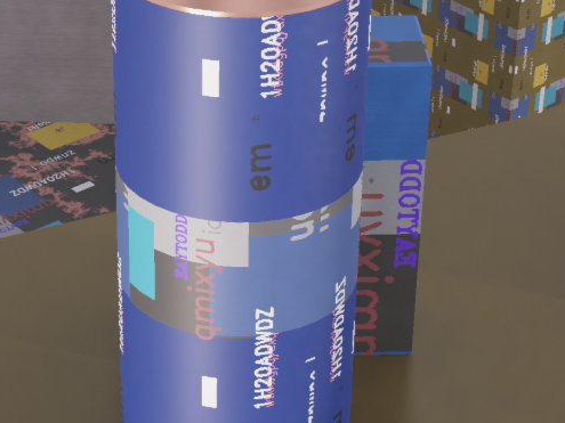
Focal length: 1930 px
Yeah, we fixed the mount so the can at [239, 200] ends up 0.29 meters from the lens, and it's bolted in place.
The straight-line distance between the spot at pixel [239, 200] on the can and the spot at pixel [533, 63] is 1.42 meters.
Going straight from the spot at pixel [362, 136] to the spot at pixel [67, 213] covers 2.065 meters.
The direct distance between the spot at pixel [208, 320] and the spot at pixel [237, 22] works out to 0.052 meters.
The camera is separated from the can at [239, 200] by 0.29 meters.
